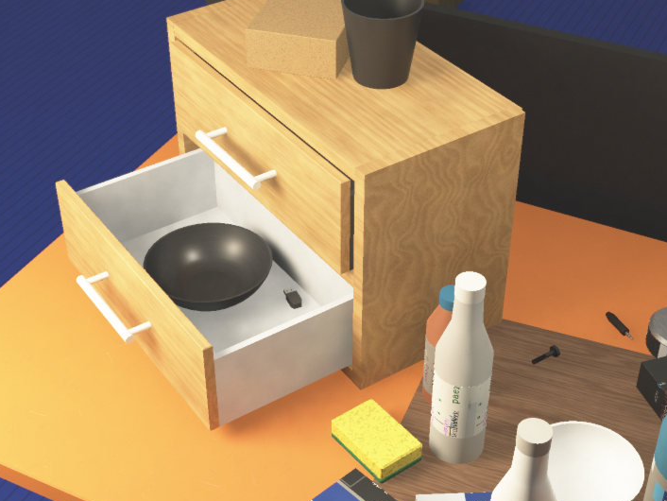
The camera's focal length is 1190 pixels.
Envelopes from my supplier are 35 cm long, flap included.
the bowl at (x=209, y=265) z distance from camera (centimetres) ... 153
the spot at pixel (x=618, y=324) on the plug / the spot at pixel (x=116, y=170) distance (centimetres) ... 223
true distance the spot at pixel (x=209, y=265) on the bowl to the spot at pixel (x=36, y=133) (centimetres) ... 223
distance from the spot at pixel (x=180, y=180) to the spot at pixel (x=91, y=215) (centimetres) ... 19
